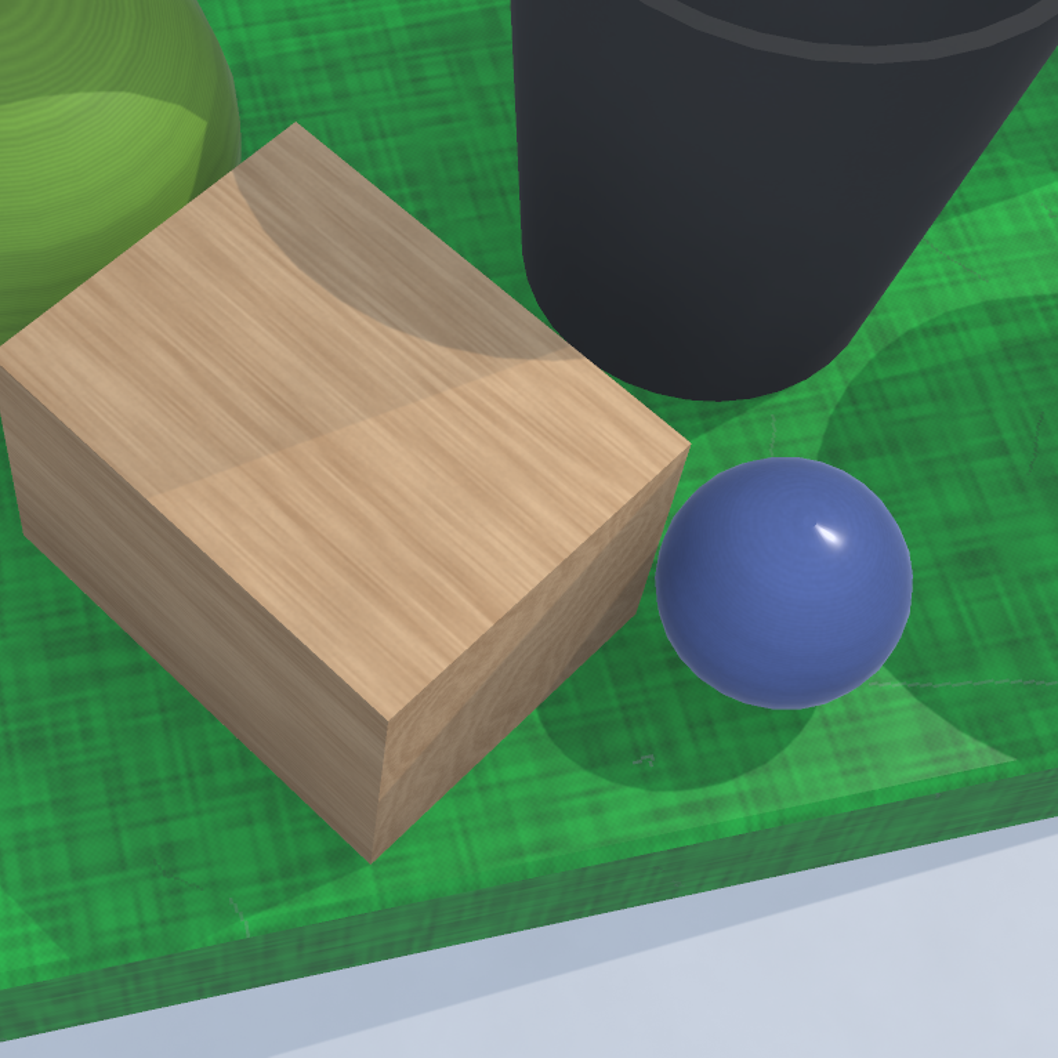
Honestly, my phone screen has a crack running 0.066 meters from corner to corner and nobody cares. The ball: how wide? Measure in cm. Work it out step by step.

Distance ≈ 34.5 cm
Opposite edges: (694, 493), (874, 673)
Size in the image = √((874 − 694)² + (673 − 493)²) = 255 px
Focal length ≈ 2240 px
Real size = distance × size in the image ÷ focal length = 34.5 × 255 ÷ 2240 = 3.9 cm
